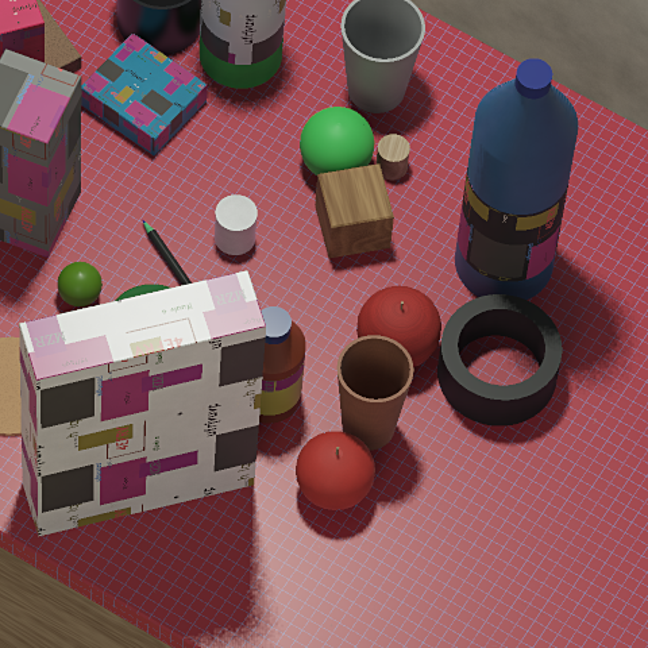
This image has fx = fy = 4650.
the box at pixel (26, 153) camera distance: 3.99 m
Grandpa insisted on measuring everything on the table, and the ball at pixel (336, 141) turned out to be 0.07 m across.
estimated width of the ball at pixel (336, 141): 0.07 m
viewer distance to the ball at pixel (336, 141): 4.46 m
